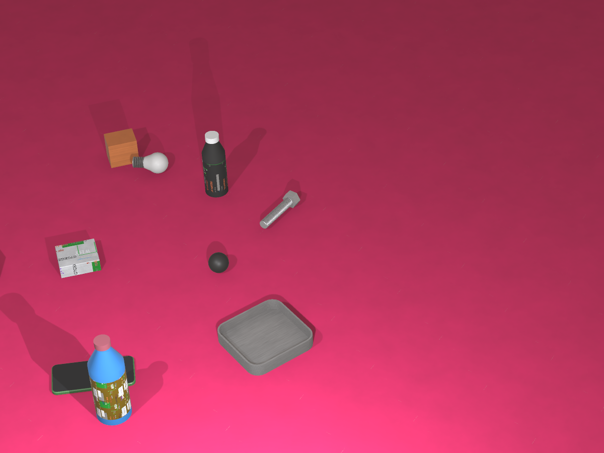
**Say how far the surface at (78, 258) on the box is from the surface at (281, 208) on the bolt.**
Roughly 0.45 m in a straight line.

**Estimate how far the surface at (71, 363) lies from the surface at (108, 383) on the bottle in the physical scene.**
It's about 0.21 m.

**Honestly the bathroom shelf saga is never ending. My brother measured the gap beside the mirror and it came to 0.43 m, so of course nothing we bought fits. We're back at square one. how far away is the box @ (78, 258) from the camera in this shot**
Maybe 2.99 m.

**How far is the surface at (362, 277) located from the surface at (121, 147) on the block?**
Looks like 0.67 m.

